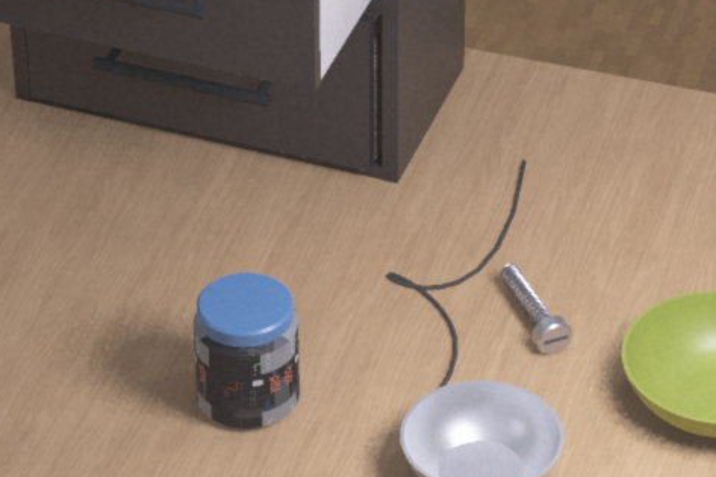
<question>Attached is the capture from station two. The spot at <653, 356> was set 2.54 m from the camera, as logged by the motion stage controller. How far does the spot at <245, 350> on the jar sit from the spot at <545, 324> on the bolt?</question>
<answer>about 0.25 m</answer>
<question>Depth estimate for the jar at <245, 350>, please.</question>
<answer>about 2.45 m</answer>
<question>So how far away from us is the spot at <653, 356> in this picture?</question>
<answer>2.54 m</answer>
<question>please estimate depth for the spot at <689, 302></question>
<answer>about 2.55 m</answer>
